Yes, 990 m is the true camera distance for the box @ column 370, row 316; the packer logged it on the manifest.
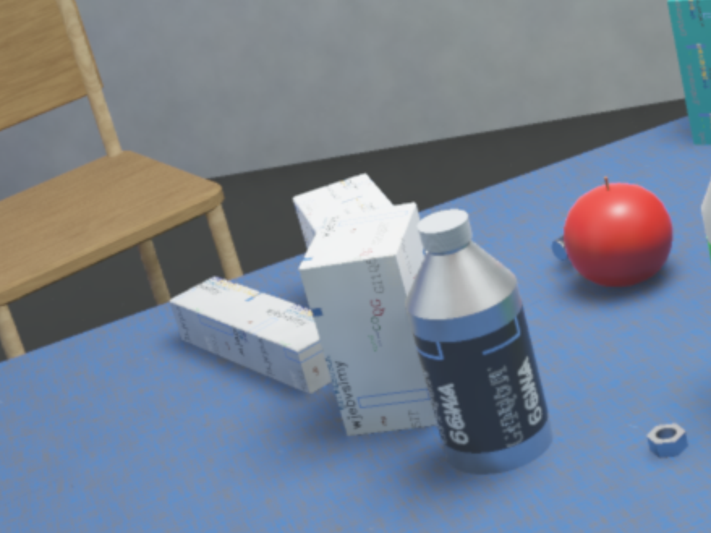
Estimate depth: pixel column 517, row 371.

928 millimeters

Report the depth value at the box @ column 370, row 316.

That 990 m doesn't fit this picture. I'd estimate 990 millimeters.

